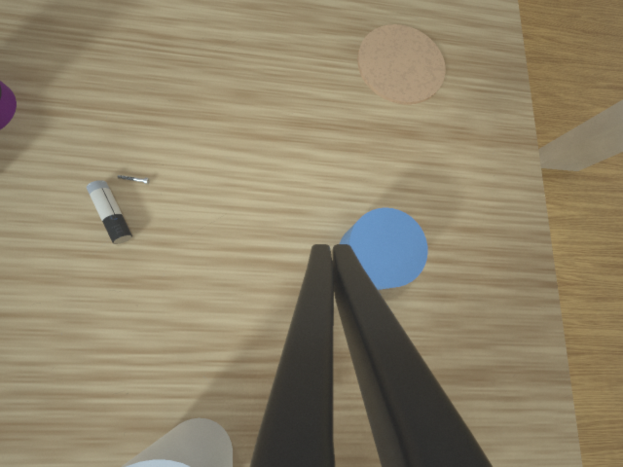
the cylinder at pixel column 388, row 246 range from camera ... 22.8 cm
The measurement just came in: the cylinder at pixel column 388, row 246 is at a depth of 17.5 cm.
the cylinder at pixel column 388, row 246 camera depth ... 17.5 cm
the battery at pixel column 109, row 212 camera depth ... 18.3 cm
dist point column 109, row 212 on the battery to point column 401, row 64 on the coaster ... 22.7 cm
